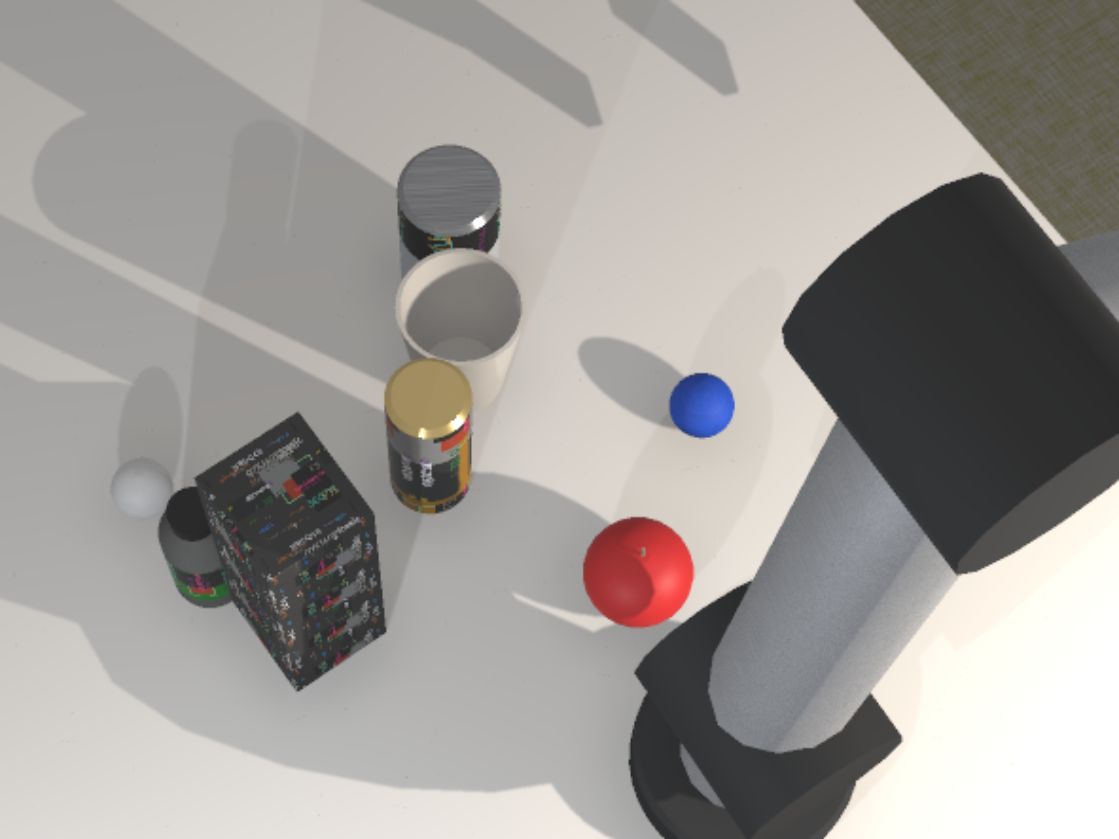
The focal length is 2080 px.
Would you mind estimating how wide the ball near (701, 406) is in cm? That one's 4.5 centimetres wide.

4.5 centimetres.

